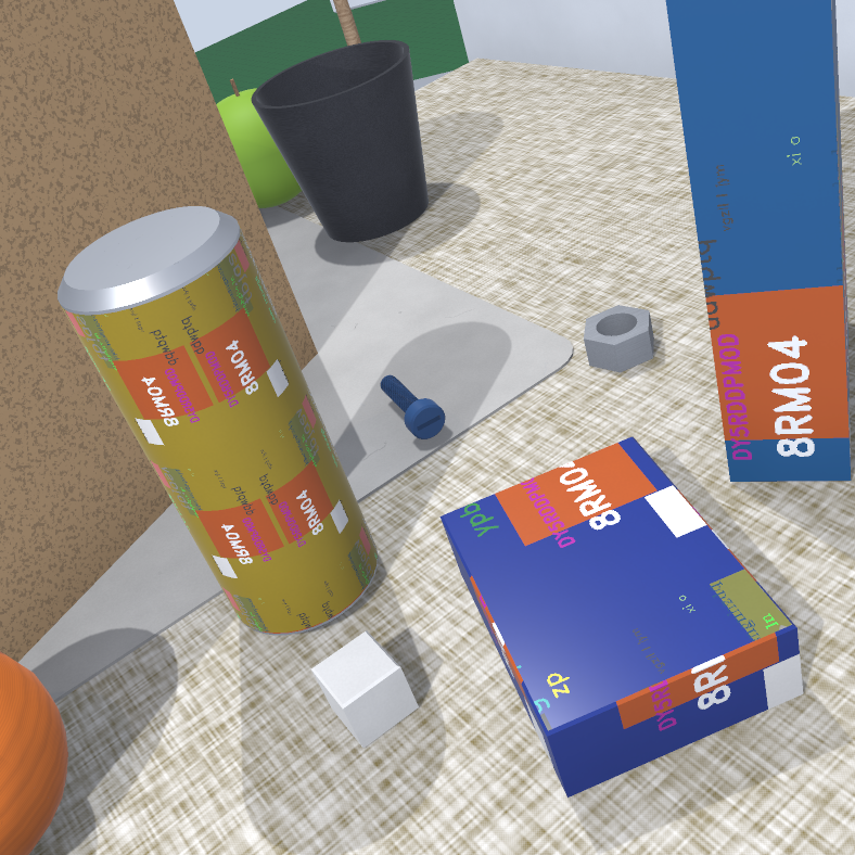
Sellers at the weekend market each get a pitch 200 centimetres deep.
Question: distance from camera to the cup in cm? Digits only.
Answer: 51.8

